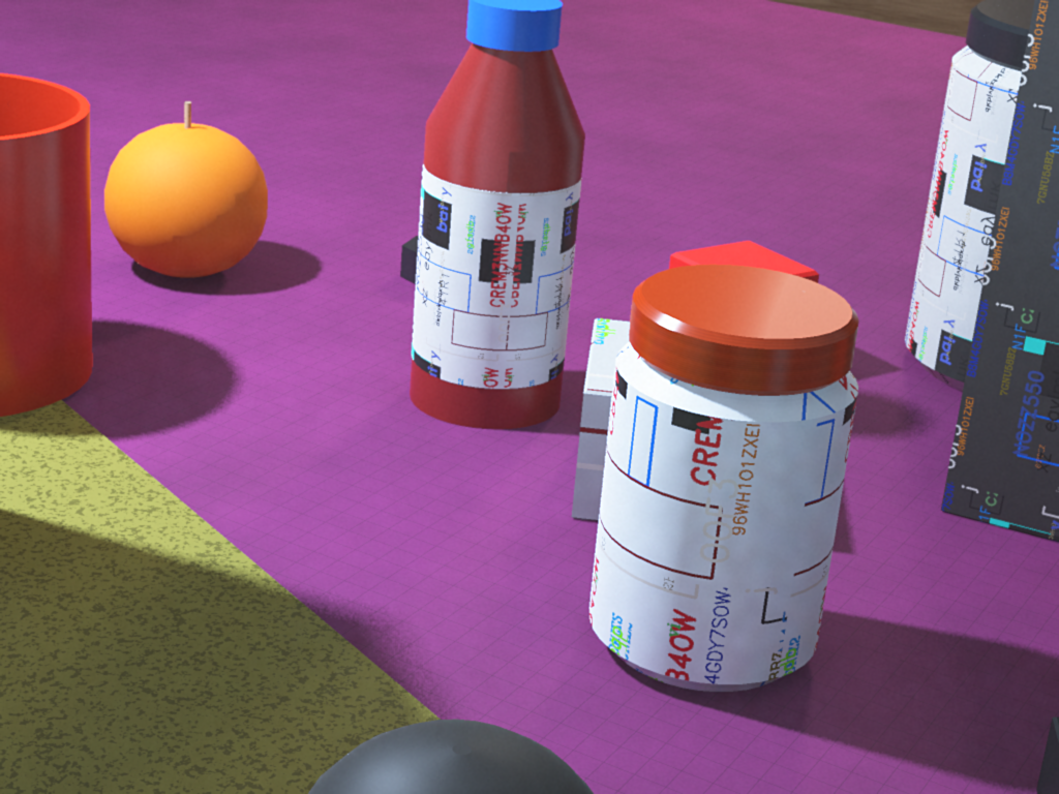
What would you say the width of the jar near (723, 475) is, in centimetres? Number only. 6
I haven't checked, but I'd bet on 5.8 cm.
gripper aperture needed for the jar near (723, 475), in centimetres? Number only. 6
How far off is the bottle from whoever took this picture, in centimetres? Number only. 61.2
